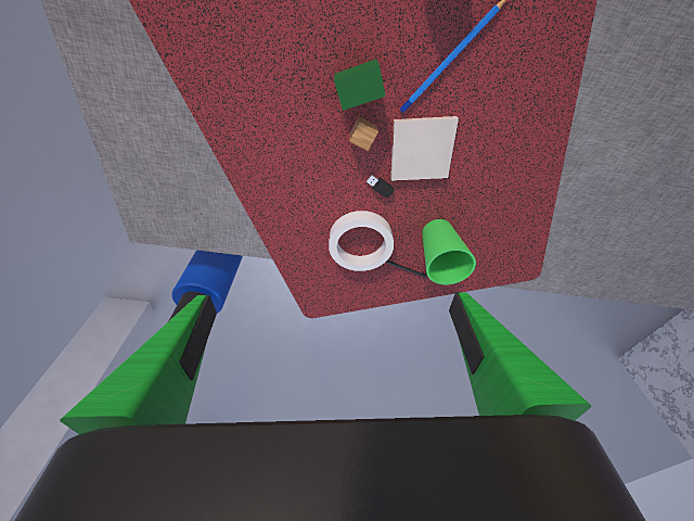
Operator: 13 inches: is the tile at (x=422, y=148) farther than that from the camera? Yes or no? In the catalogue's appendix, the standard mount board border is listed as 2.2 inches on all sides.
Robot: yes
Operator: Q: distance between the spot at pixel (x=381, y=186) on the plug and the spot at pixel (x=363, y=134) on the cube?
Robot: About 3.2 inches apart.
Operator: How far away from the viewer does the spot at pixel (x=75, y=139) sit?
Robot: Somewhere near 44.5 inches.
